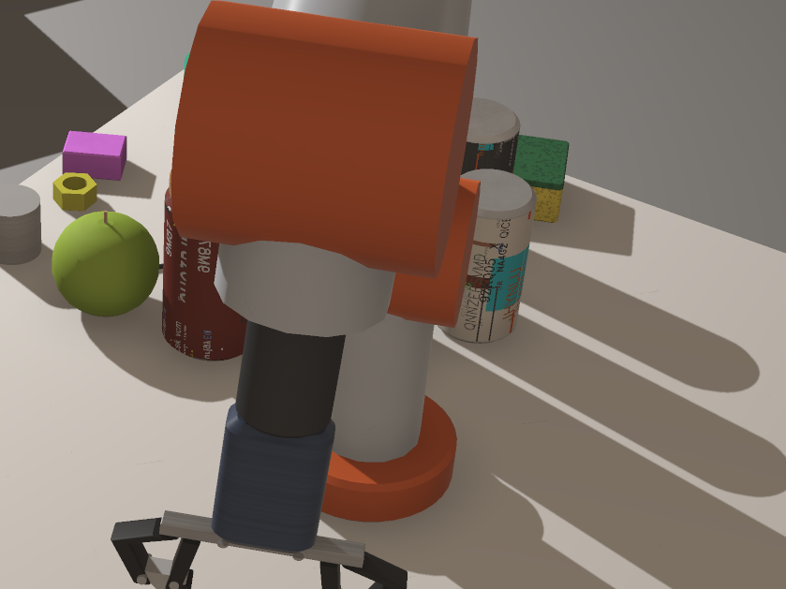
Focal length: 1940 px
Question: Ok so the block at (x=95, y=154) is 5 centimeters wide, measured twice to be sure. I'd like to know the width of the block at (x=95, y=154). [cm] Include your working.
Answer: True size = 5.0 cm (as stated)
No estimate is needed, so the answer is 5.0 cm.
